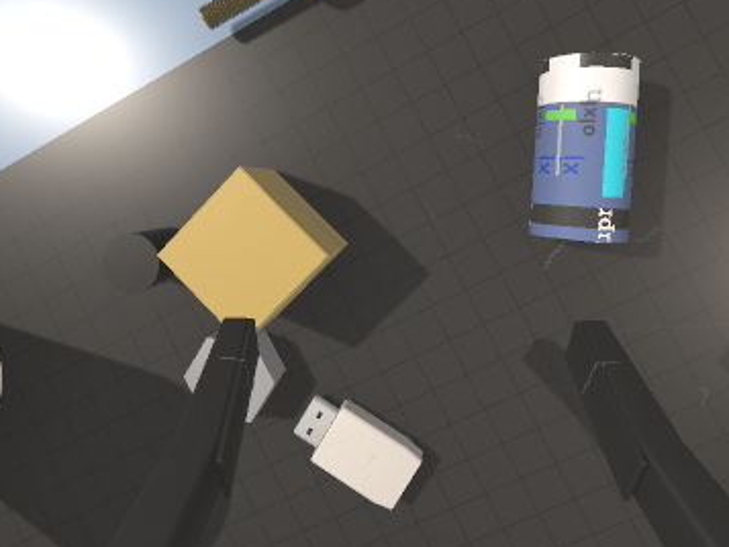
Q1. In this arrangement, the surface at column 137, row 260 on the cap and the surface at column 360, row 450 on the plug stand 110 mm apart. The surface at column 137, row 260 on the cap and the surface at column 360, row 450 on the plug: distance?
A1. 110 mm

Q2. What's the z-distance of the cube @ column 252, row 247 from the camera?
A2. 180 mm

